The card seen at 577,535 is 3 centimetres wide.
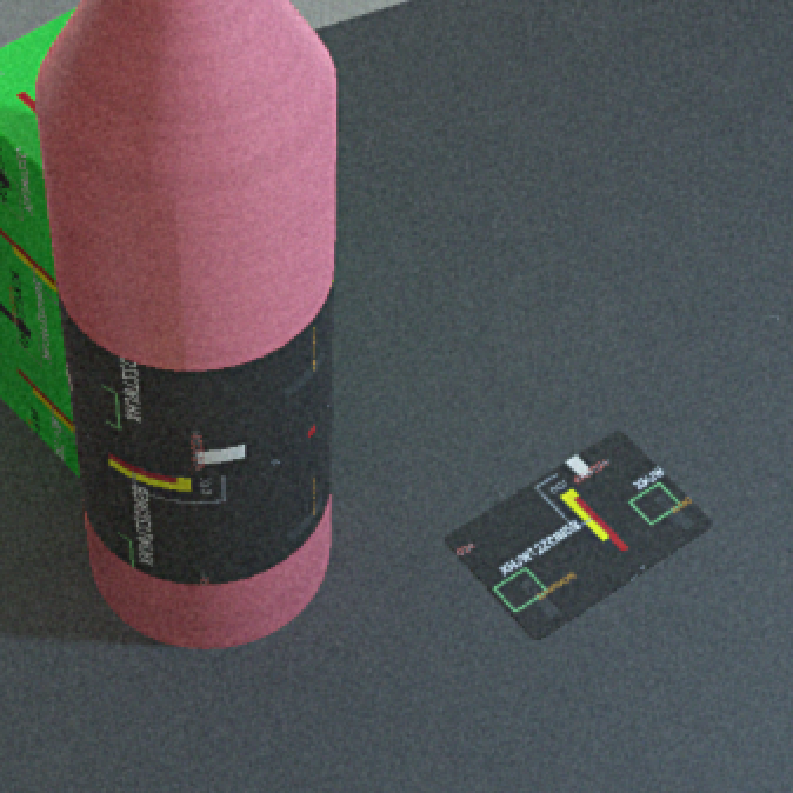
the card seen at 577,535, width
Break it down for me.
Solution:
Real span = 3.0 cm, as given
Answer: 3.0 cm
